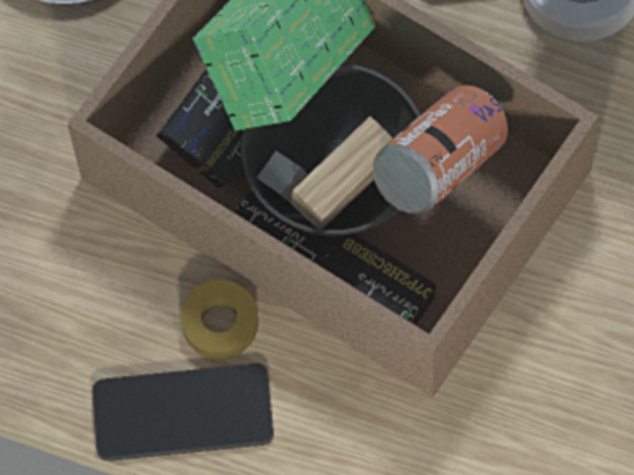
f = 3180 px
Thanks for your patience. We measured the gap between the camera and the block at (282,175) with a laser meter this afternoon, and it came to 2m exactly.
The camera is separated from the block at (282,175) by 2m.
